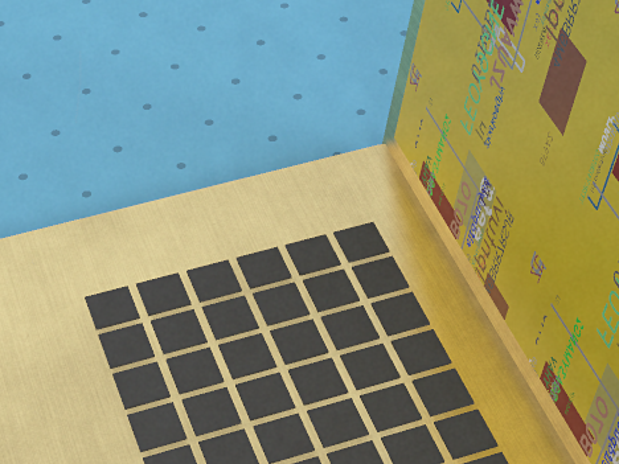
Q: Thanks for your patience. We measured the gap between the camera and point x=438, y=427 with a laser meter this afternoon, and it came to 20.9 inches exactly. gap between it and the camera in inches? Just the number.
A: 20.9
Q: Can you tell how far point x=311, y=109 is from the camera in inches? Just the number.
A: 26.2
